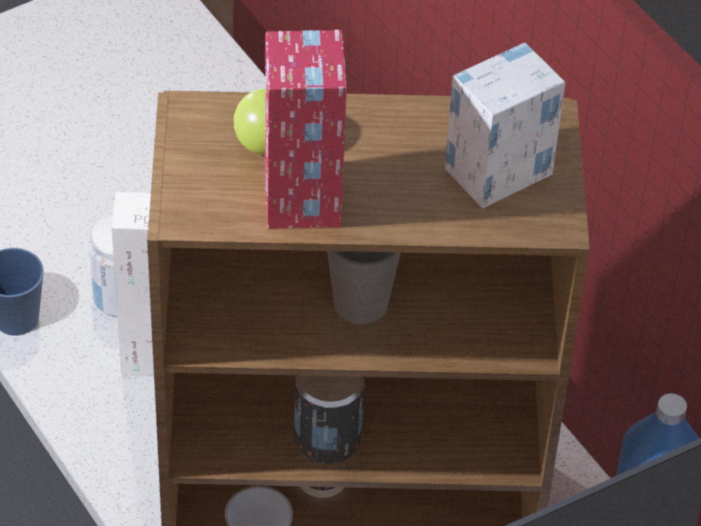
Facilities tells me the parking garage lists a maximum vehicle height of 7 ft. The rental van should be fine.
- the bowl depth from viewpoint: 9 ft.
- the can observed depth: 8 ft.
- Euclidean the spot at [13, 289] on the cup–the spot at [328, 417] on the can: 2 ft.
